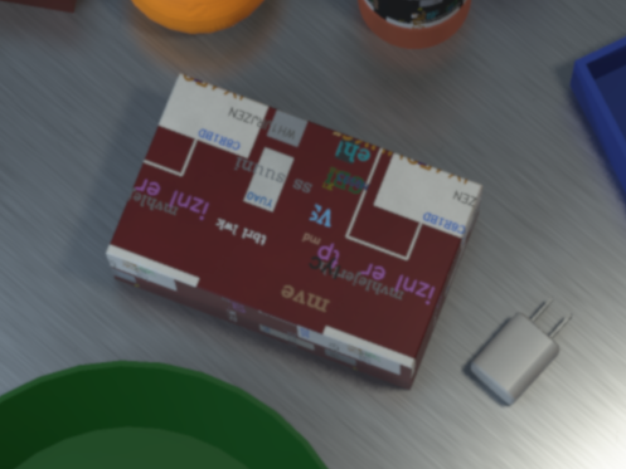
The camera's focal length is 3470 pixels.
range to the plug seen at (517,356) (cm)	175
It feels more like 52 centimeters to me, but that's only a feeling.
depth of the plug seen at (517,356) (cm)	175
